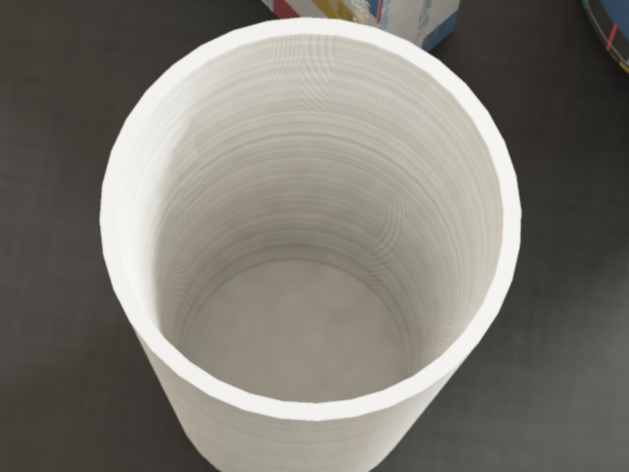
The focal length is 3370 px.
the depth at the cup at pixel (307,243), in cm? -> 70.9
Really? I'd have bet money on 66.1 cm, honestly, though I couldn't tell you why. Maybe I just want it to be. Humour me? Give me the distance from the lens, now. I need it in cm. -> 70.9
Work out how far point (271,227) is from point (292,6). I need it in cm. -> 5.3
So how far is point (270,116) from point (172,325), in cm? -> 6.2
